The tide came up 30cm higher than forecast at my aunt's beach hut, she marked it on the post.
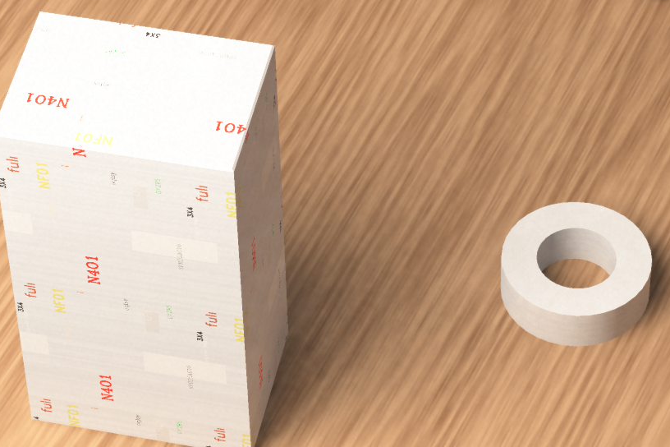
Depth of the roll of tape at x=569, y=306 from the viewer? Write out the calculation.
Actual size ≈ 5.9 cm
Edges: (501, 274), (650, 274)
Size in pixels = 650 - 501 = 149 px
Focal length ≈ 3190 px
Depth = focal length × actual size / size in pixels = 3190 × 5.9 / 149 = 126.3 cm
